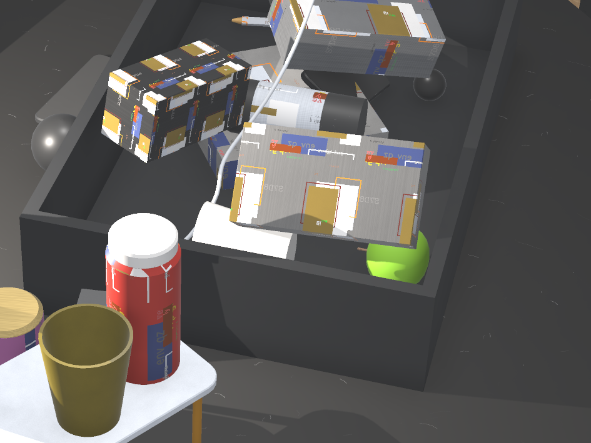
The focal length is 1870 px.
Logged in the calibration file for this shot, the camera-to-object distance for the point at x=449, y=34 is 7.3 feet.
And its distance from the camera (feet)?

7.3

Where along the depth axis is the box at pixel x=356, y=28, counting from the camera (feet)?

6.6

